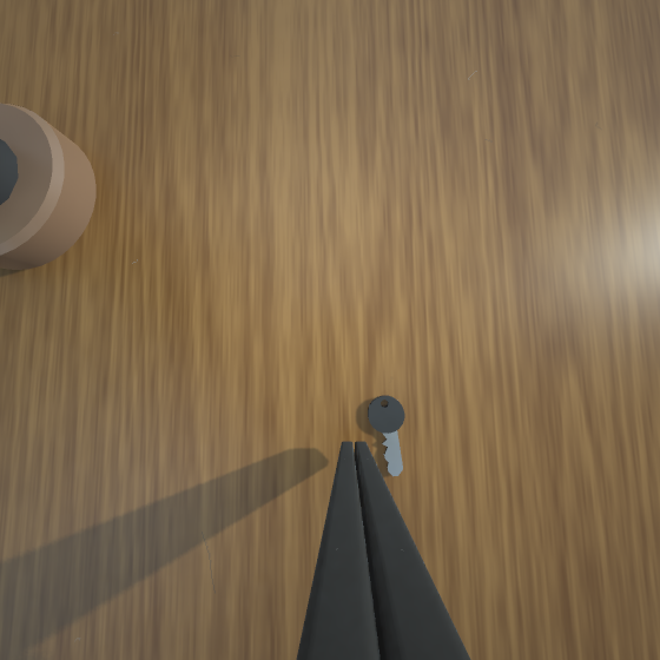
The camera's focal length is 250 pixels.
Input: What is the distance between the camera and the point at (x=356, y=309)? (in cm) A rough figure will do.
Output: approx. 13 cm
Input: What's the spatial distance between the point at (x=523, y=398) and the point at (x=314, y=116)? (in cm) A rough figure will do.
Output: approx. 20 cm
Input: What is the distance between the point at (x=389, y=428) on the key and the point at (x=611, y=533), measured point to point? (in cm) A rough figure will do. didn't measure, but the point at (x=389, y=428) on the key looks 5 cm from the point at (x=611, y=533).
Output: approx. 12 cm
